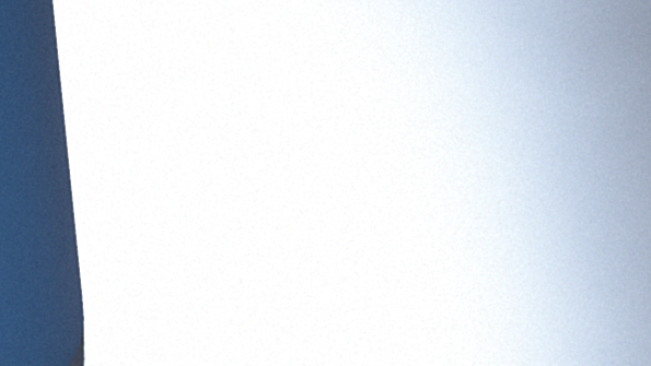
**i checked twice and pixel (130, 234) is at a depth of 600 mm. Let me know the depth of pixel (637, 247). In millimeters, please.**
592 mm.

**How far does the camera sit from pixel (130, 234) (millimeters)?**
600 mm.

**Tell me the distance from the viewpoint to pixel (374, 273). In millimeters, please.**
589 mm.

